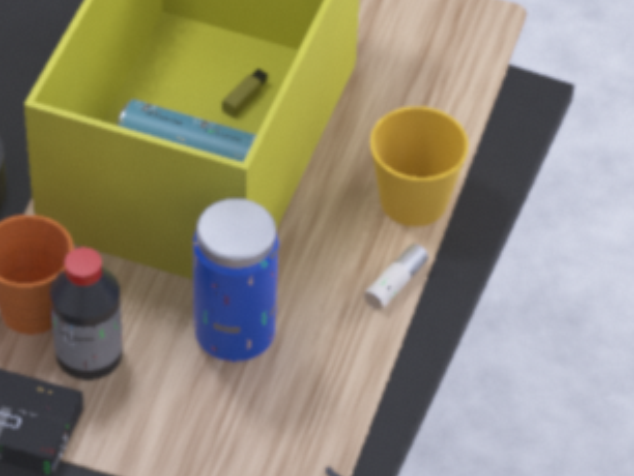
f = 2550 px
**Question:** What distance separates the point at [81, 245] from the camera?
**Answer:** About 2.28 meters

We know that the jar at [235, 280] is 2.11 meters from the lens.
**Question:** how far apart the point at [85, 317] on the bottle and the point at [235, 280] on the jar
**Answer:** About 0.13 meters

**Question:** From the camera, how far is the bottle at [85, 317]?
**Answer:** About 2.12 meters

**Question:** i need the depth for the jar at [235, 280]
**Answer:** 2.11 meters

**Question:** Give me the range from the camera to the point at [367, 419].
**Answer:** About 2.17 meters

